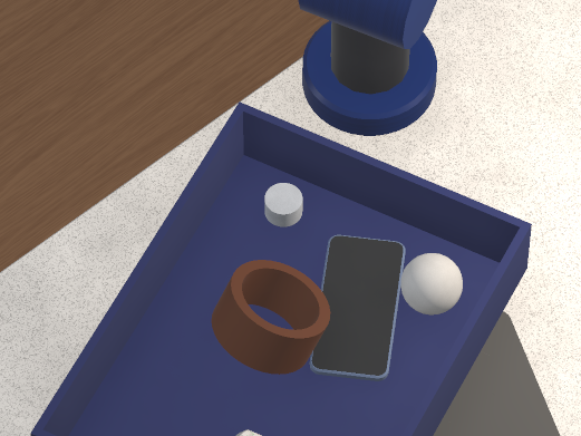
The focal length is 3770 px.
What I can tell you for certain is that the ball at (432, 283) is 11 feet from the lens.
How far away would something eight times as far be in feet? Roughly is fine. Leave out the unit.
88
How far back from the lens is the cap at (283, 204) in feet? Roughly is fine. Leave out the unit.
11
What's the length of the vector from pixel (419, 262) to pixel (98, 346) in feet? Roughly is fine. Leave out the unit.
1
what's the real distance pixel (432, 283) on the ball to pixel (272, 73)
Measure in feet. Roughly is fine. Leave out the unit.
4
